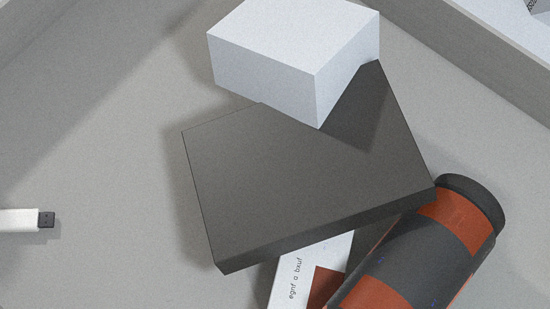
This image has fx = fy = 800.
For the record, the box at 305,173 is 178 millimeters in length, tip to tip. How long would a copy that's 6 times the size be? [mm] 1068 millimeters
